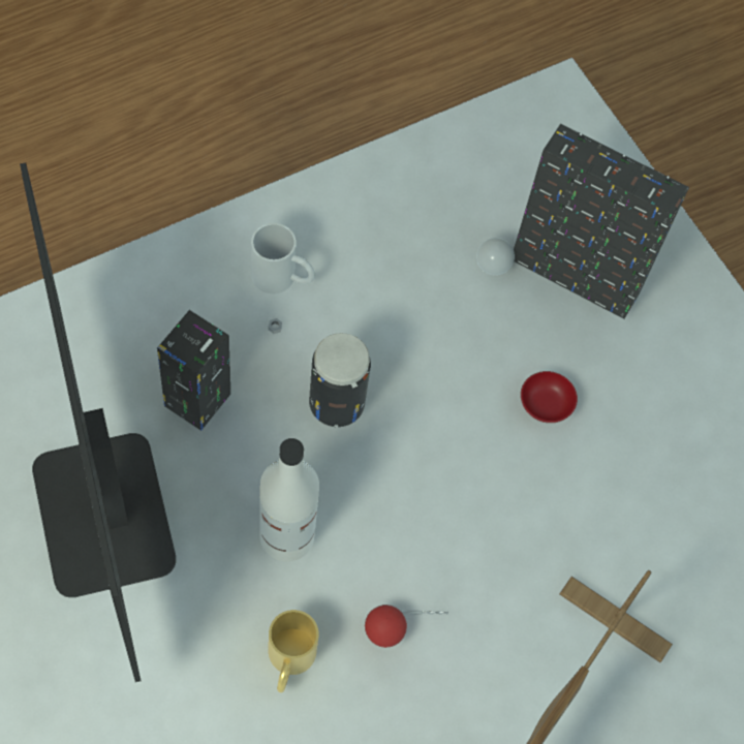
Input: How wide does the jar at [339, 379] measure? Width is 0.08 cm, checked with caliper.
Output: 0.08 cm can't be right. It looks like about 0.08 meters.
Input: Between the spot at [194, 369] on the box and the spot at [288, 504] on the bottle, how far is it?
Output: 0.23 meters.
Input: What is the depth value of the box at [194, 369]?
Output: 1.99 meters.
